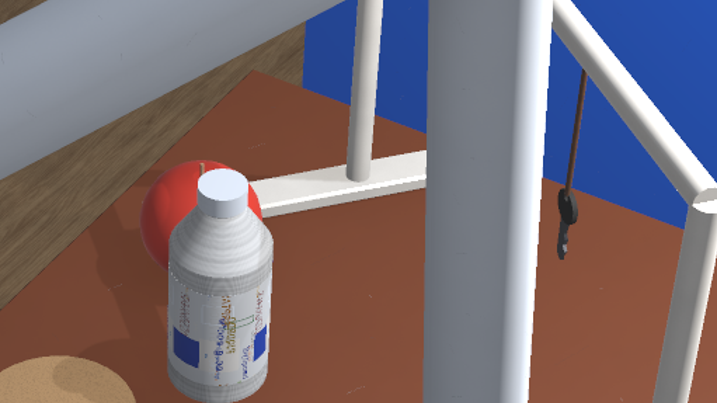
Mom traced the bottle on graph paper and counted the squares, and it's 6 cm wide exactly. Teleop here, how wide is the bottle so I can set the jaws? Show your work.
Physical span ≈ 6.0 cm (your figure)
Answer: 6.0 cm
